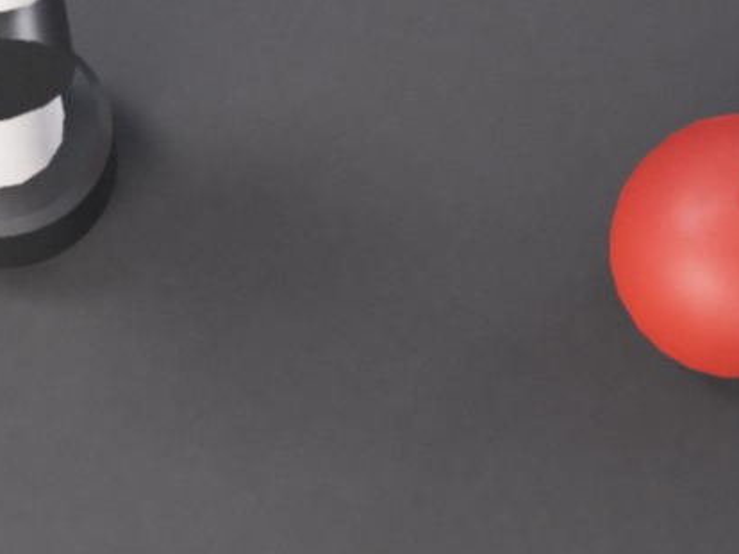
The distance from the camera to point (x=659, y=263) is 1.037 m.
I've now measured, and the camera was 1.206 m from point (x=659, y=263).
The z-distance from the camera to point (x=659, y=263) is 1.206 m.
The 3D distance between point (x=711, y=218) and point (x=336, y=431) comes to 0.169 m.
